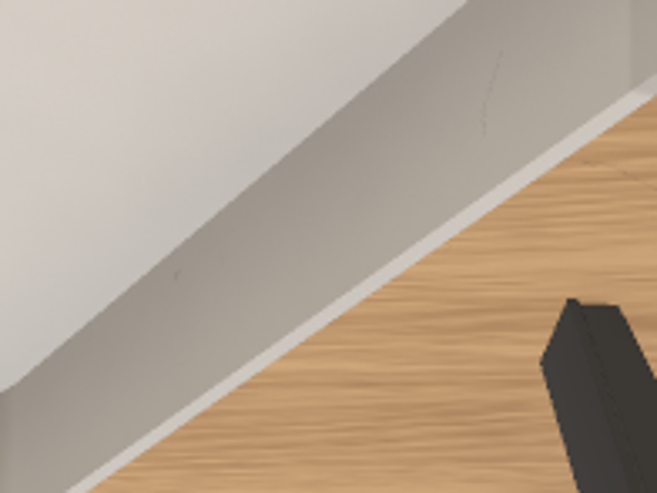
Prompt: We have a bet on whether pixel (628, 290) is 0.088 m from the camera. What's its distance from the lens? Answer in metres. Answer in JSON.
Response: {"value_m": 0.279}

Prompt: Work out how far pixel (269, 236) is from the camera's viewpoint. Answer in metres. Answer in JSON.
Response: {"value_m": 0.219}

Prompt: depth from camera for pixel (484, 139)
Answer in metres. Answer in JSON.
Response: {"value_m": 0.186}

